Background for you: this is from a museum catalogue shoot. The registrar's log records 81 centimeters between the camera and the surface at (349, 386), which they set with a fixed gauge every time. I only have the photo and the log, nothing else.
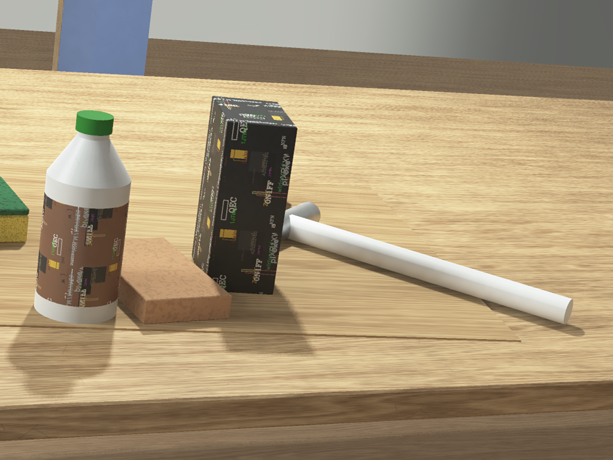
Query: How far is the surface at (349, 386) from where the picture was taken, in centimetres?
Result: It's 81 centimeters.
